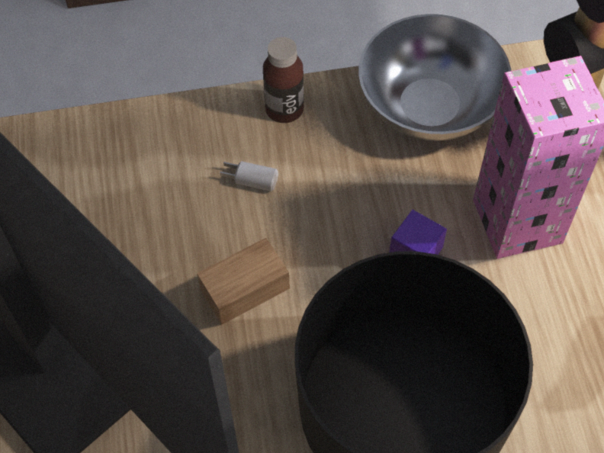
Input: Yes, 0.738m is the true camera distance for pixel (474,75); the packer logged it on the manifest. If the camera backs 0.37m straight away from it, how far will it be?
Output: 1.108m
